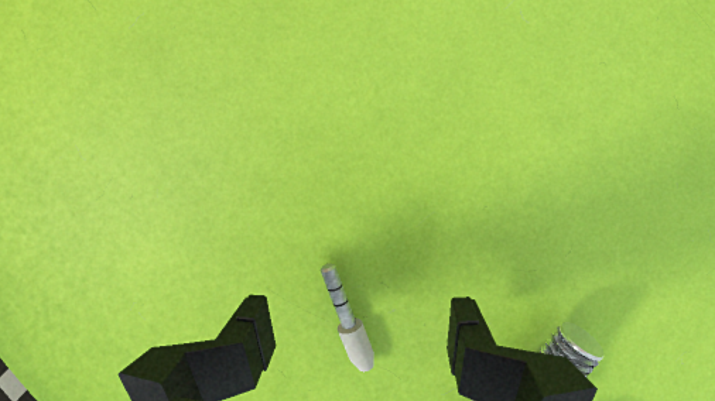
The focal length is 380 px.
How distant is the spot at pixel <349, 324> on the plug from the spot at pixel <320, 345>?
2.7 cm

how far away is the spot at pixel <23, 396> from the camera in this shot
29.9 cm

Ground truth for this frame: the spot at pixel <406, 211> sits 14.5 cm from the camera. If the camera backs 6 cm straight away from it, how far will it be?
20.5 cm

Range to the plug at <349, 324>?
15.3 cm

